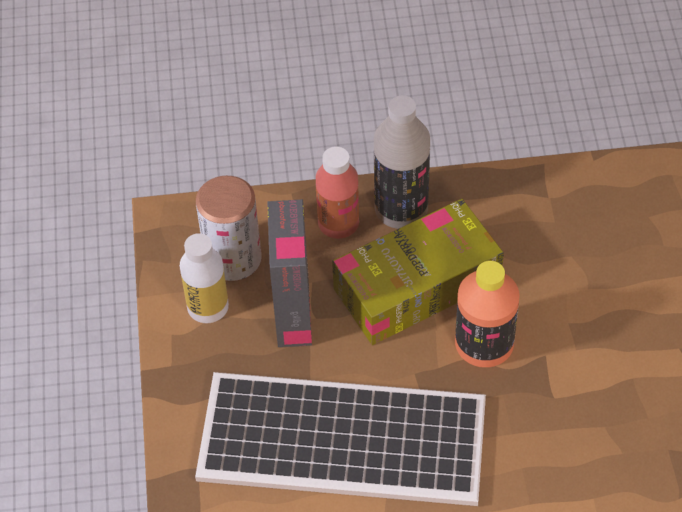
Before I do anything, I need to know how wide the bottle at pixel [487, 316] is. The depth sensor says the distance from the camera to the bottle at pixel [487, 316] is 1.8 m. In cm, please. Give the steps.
Depth = 180.0 cm (as stated)
Endpoints: (457, 311), (517, 316)
Apparent span = √((517 - 457)² + (316 - 311)²) = 60 px
Focal length ≈ 1690 px
Physical span = depth · apparent span / focal length = 180.0 · 60 / 1690 = 6.4 cm
